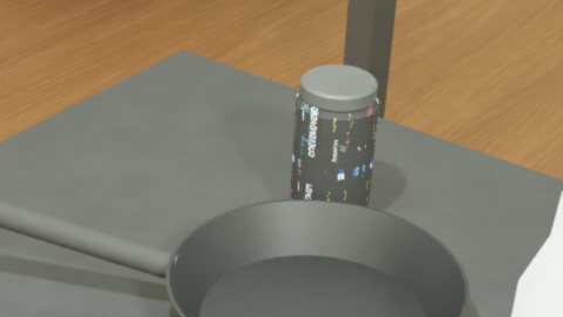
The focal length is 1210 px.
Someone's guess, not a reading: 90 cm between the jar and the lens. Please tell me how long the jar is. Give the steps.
Distance ≈ 106.0 cm
Opposite edges: (328, 199), (341, 64)
Apparent size = √((341 − 328)² + (199 − 64)²) = 136 px
Actual size = distance × apparent size / focal length = 106.0 × 136 / 1210 = 11.9 cm
